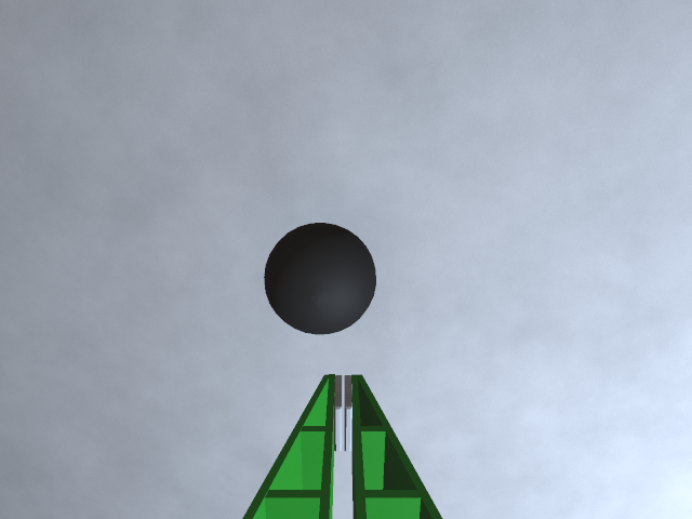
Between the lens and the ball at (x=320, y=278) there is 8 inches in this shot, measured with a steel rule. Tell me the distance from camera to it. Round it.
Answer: 8 inches
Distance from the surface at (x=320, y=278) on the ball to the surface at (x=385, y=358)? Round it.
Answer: 4 inches
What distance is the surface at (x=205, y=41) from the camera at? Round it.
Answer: 9 inches
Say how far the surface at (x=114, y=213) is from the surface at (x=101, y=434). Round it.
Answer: 7 inches
